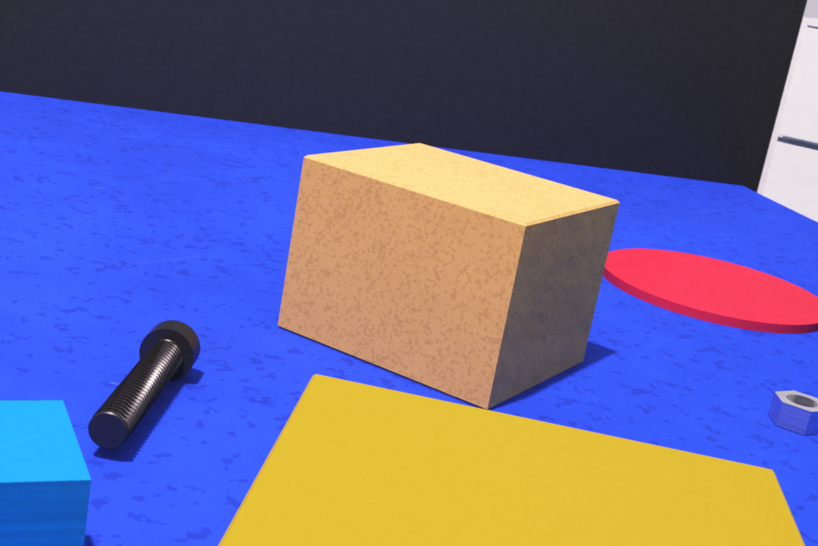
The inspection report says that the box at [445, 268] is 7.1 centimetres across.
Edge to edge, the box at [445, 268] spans 7.1 centimetres.
